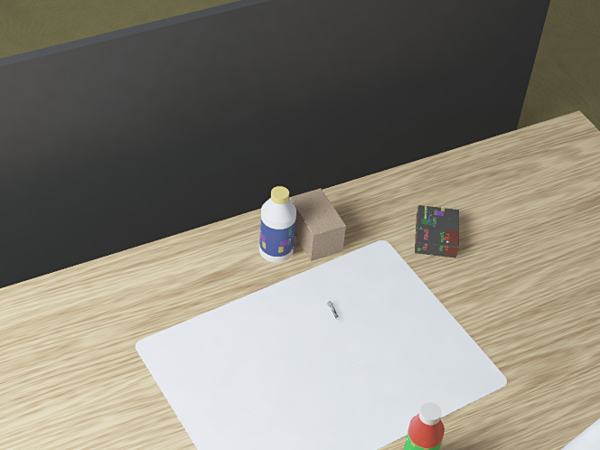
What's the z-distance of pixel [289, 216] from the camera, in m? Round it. Approximately 1.9 metres.
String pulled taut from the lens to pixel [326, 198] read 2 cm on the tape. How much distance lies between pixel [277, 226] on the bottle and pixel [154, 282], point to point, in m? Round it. Approximately 0.2 metres.
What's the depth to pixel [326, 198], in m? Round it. 2 cm can't be right. It looks like about 2 metres.
